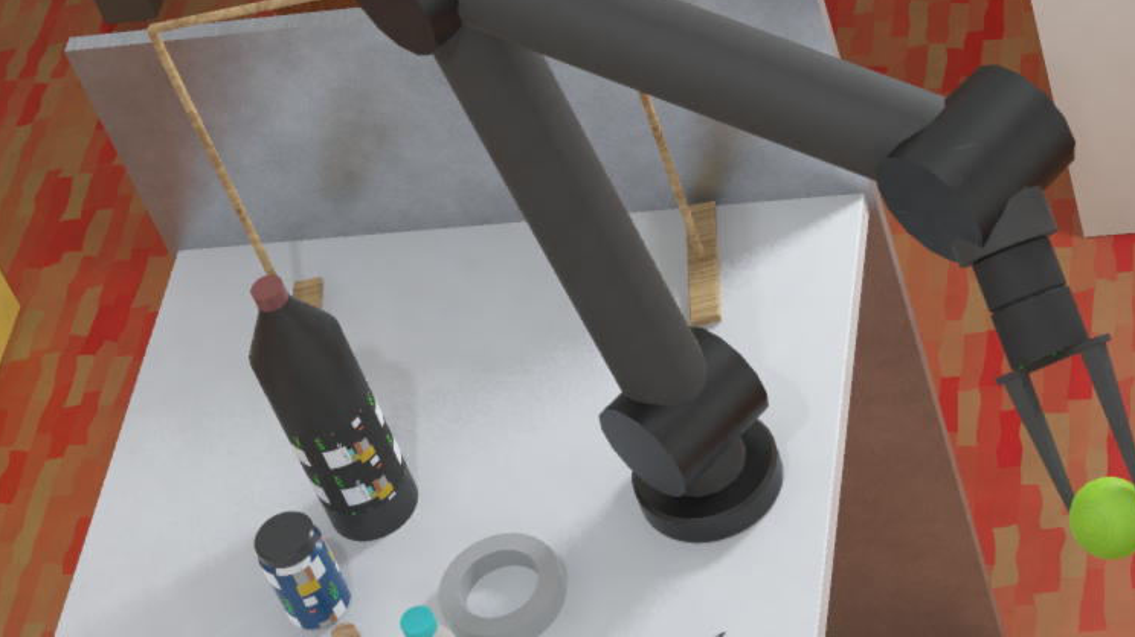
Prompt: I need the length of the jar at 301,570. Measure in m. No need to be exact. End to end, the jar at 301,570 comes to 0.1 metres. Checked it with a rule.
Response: 0.1

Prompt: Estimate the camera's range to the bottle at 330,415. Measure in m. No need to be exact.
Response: 2.4

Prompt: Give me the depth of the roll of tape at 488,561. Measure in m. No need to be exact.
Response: 2.4

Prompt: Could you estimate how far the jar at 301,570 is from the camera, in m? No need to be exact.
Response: 2.4

